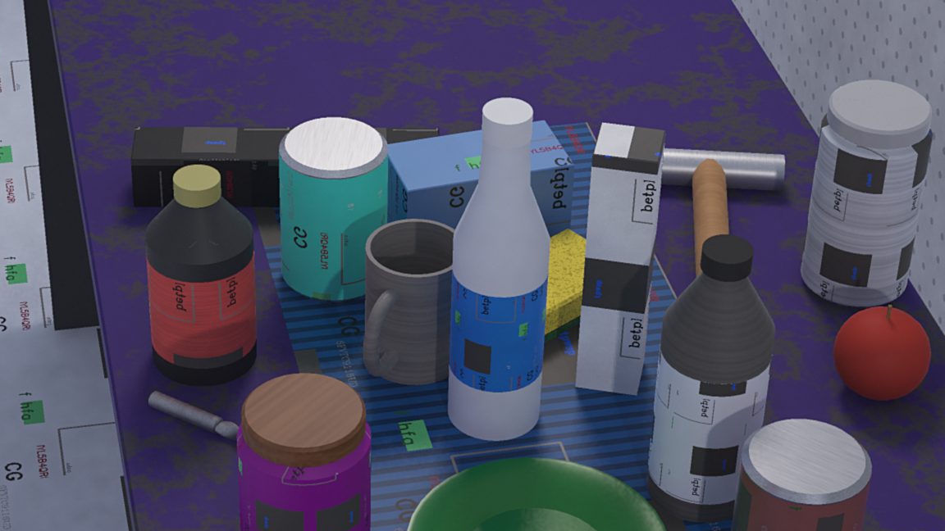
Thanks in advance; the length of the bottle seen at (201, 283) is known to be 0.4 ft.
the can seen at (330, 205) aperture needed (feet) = 0.2
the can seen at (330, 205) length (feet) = 0.3
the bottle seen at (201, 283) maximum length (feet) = 0.4
